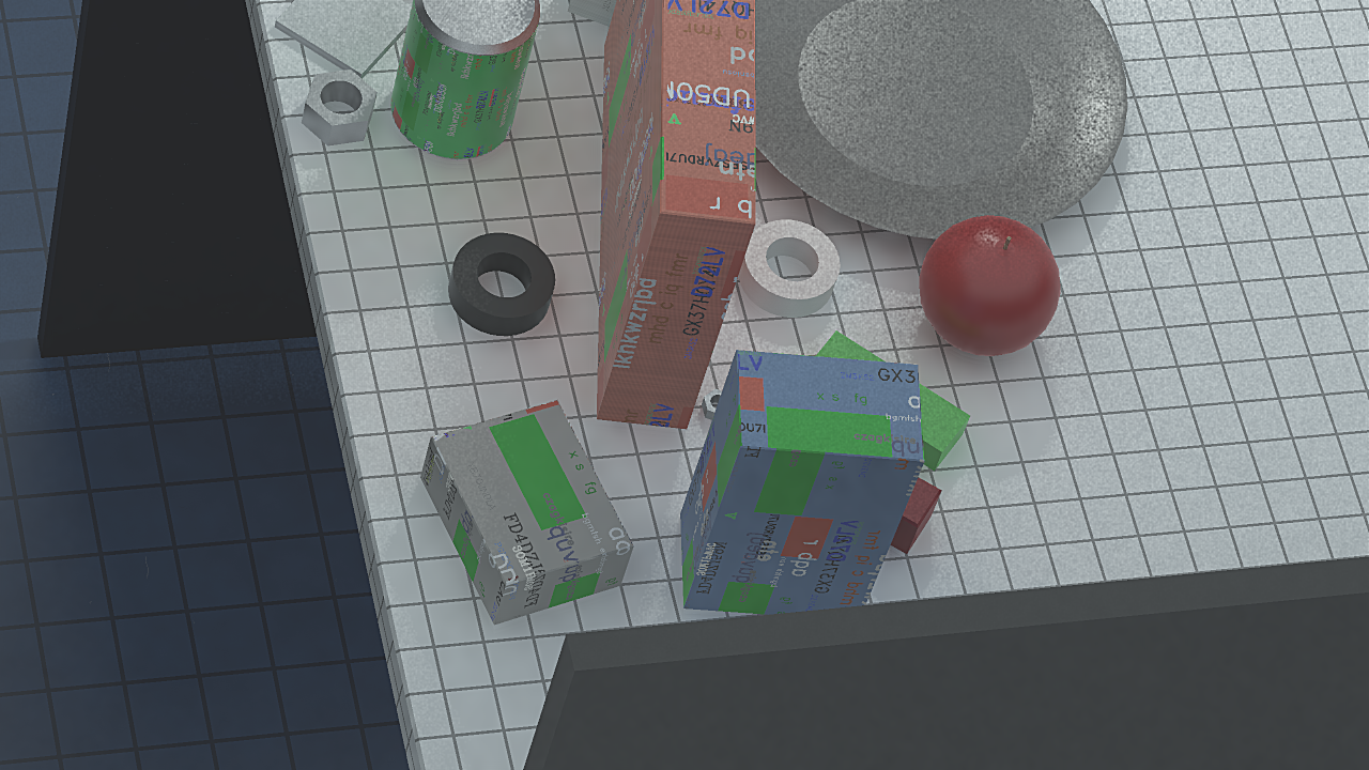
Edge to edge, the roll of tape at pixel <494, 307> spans 0.06 metres.
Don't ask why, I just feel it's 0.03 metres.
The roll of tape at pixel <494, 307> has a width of 0.06 metres.
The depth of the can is 2.83 metres.
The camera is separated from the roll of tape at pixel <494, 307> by 2.82 metres.
